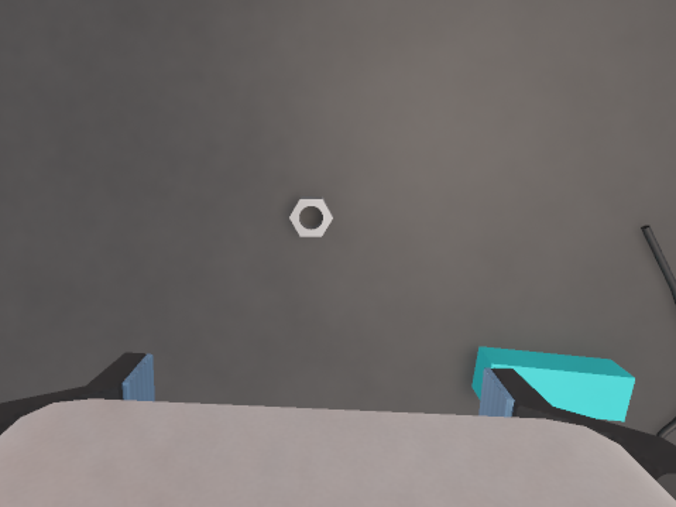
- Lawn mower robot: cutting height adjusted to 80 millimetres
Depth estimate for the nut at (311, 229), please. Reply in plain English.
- It's roughly 374 millimetres from the lens.
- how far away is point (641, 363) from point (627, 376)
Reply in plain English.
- About 46 millimetres, straight-line.
